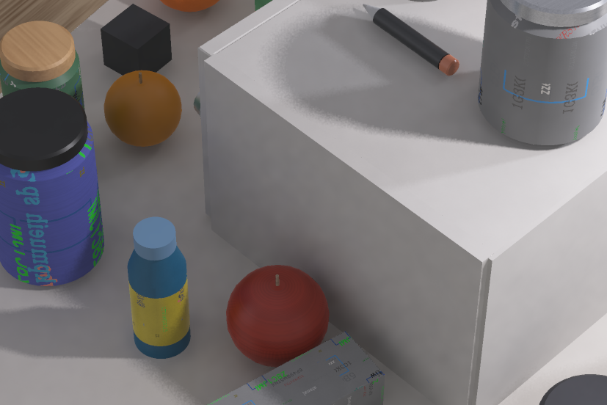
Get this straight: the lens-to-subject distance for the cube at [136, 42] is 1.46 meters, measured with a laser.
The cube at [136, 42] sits 1.46 meters from the camera.
